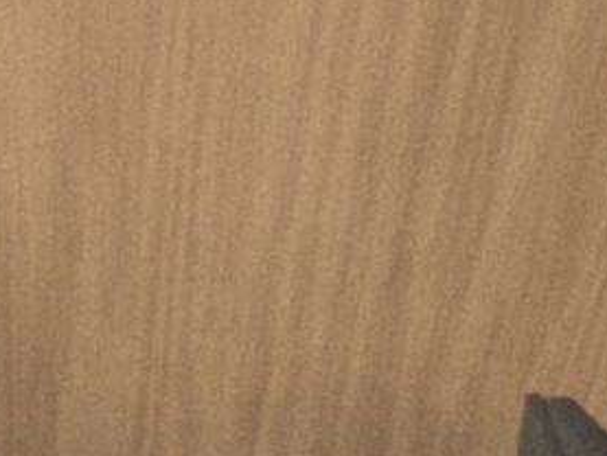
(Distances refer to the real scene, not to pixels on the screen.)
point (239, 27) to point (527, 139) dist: 4.6 cm
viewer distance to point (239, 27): 12 cm
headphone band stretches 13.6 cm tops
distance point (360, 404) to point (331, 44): 6.6 cm
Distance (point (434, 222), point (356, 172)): 1.6 cm
